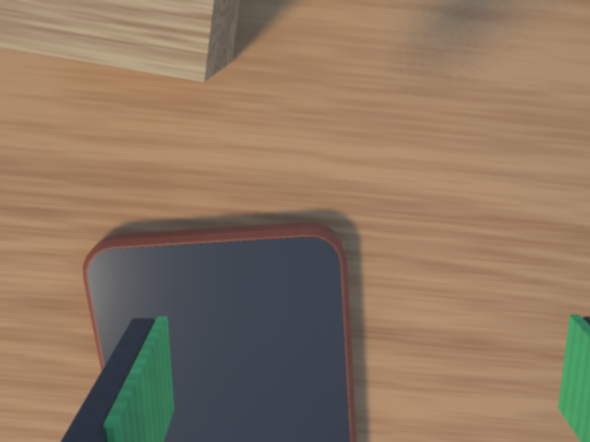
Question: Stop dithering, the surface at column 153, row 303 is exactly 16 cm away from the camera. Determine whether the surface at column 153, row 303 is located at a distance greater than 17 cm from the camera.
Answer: no

